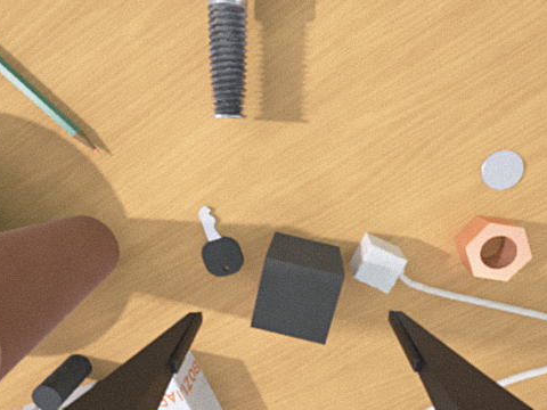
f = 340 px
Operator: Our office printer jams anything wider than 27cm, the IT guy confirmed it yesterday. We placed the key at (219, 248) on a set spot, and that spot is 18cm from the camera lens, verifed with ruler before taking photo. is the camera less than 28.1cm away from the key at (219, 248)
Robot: yes
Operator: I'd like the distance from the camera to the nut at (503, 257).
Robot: 15.7cm
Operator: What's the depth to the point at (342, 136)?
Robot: 16cm
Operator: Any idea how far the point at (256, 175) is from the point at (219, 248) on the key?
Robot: 4.4cm
